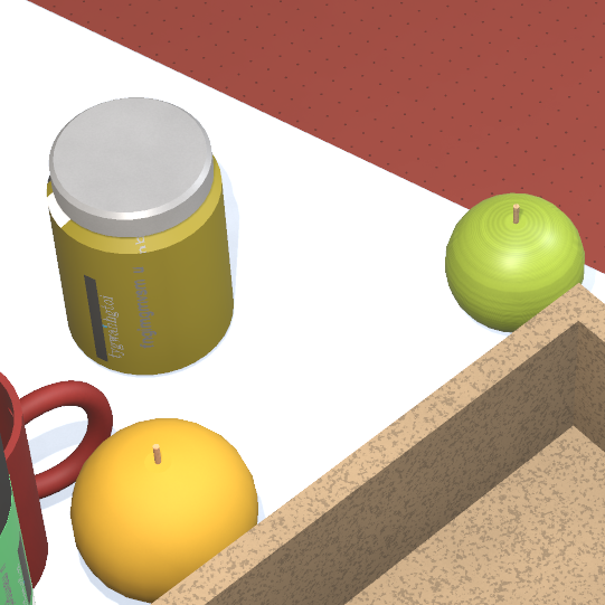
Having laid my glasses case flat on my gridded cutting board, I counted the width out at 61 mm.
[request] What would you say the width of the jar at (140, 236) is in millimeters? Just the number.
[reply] 69
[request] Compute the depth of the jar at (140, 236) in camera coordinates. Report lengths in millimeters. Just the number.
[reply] 1154
